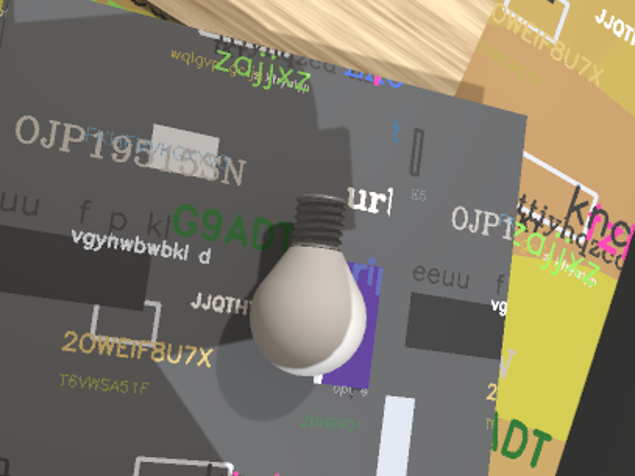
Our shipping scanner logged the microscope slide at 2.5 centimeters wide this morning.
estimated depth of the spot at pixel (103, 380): 19 centimeters
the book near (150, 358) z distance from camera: 20 centimeters
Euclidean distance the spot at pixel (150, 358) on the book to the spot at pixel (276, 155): 6 centimeters
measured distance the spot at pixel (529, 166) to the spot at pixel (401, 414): 10 centimeters
